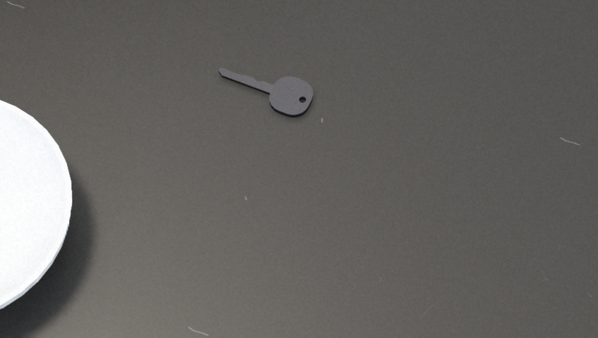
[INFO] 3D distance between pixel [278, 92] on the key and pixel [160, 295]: 13.8 centimeters
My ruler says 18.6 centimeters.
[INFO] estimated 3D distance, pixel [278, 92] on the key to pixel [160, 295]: 18.6 centimeters
